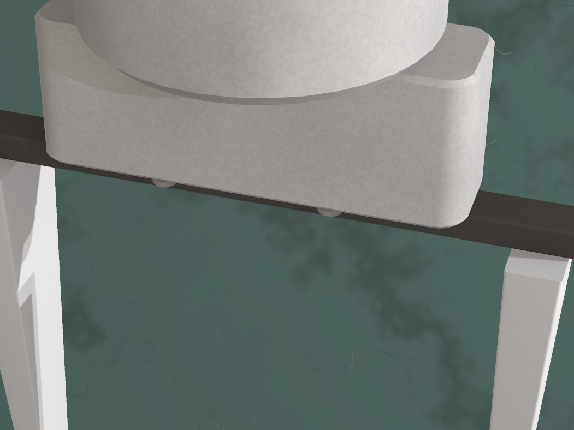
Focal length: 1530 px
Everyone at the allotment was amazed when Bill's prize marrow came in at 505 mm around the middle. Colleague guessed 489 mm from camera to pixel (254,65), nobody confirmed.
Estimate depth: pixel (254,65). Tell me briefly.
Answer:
254 mm from the camera.
